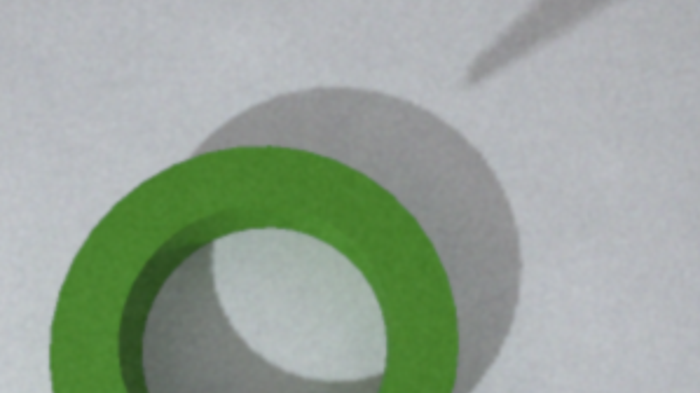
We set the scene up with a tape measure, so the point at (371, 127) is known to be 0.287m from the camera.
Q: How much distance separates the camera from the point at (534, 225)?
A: around 0.274m
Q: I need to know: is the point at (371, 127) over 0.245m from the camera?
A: yes
